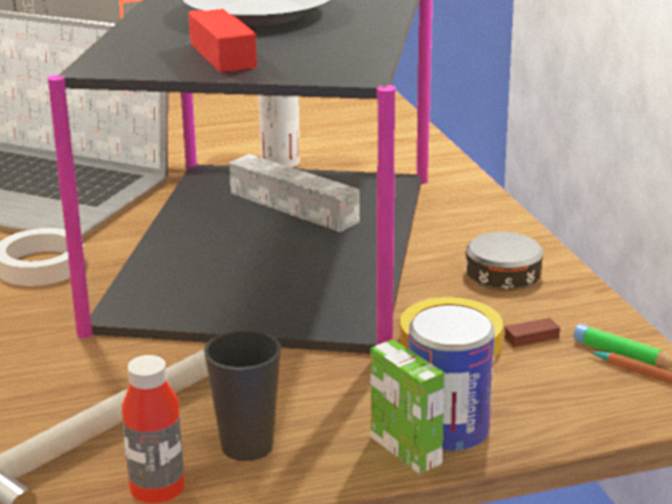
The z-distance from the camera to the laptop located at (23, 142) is 172 centimeters.
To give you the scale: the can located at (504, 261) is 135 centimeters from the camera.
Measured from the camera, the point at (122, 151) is 166 centimeters away.
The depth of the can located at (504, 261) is 135 centimeters.
